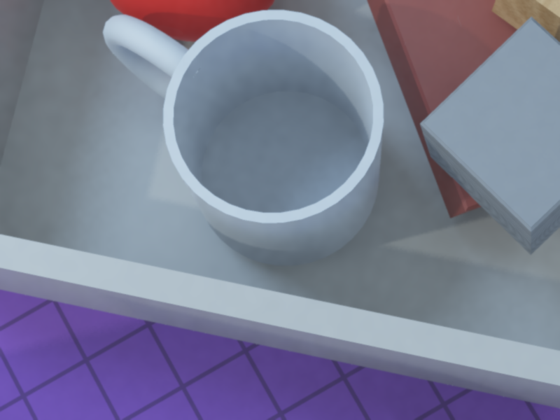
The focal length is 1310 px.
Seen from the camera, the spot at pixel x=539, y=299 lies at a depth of 0.448 m.
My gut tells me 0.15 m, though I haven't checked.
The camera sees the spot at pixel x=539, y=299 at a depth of 0.448 m.
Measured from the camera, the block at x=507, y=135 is 0.374 m away.
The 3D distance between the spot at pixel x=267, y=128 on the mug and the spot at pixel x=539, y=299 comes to 0.112 m.
